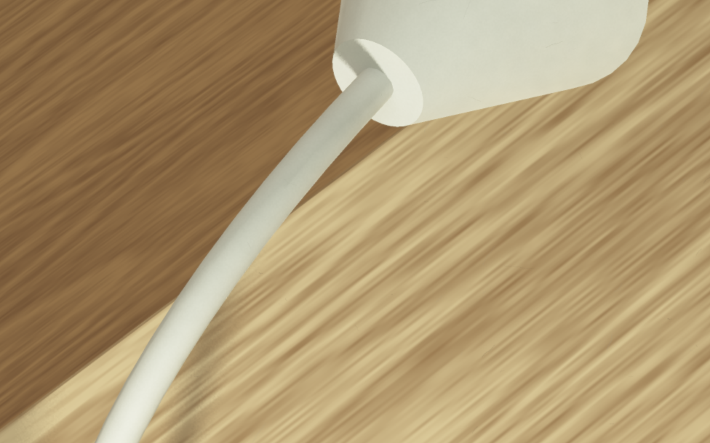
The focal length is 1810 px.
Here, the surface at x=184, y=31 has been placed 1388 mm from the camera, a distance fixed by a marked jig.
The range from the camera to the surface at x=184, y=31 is 1388 mm.
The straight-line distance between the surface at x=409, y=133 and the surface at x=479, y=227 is 53 mm.
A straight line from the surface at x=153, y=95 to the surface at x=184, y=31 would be 56 mm long.
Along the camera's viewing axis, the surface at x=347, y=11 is 505 mm out.
